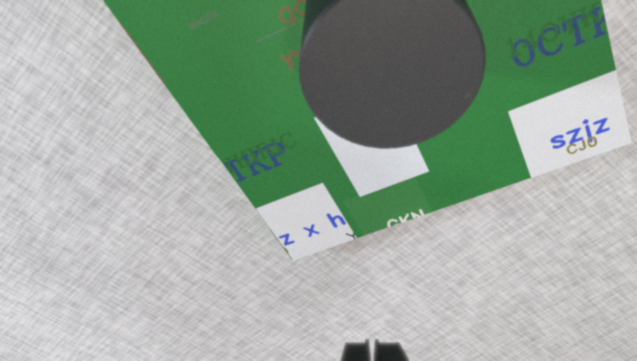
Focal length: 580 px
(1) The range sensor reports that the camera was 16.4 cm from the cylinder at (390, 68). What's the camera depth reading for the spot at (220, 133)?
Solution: 25.3 cm
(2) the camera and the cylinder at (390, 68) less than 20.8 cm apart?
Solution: yes
